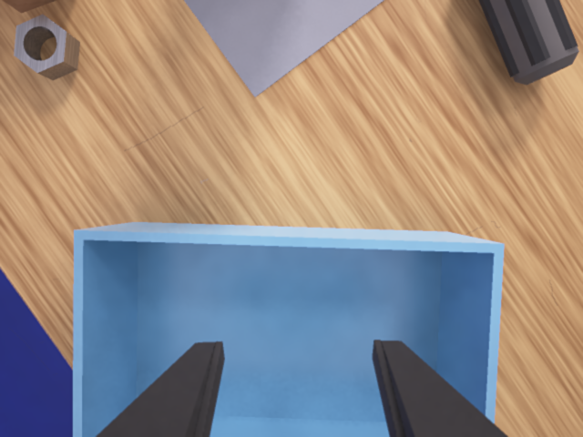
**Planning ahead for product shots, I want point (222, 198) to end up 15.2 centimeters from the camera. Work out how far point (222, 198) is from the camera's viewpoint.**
Approximately 16.6 centimeters.

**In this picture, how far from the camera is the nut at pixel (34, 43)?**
About 16 centimeters from the camera.

